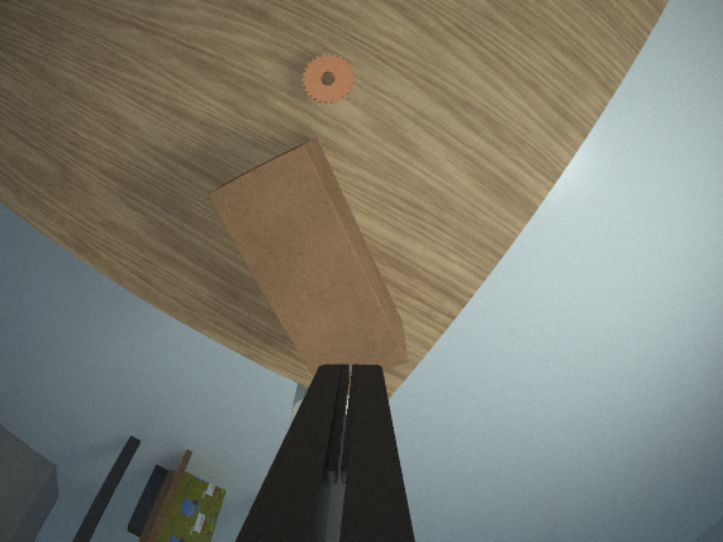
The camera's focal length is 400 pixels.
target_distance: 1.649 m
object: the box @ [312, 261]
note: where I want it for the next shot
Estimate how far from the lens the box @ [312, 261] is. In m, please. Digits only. 0.345
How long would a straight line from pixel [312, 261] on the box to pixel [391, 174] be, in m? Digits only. 0.126
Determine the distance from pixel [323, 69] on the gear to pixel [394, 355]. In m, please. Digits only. 0.284
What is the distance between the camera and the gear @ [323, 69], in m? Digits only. 0.341
